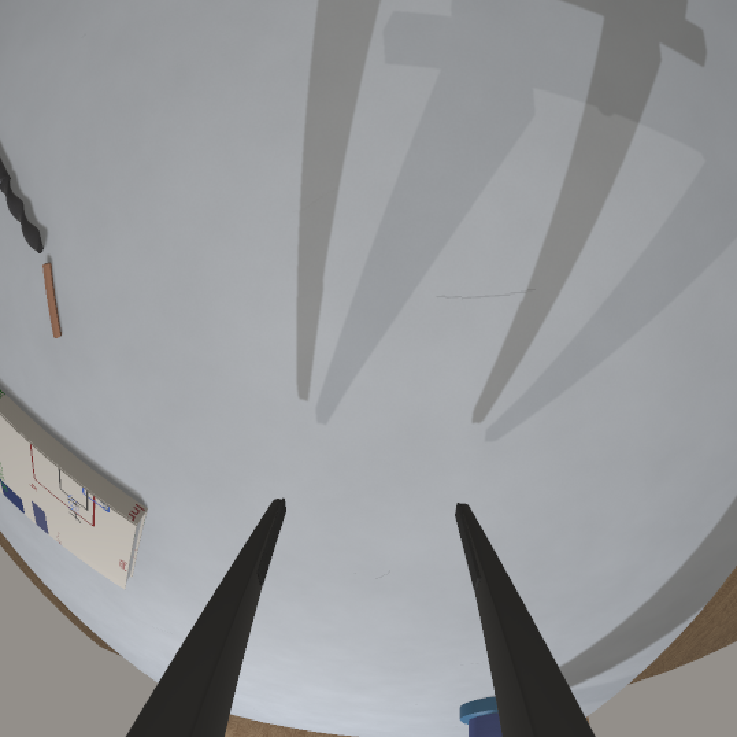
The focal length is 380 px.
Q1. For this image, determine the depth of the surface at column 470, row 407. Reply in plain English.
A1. Roughly 0.142 m.

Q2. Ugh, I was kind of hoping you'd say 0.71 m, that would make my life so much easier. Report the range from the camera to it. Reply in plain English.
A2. 0.142 m or so.

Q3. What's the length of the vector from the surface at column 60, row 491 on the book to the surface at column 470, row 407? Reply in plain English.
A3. Roughly 0.254 m in a straight line.

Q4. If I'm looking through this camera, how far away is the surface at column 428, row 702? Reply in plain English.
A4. Approximately 0.314 m.

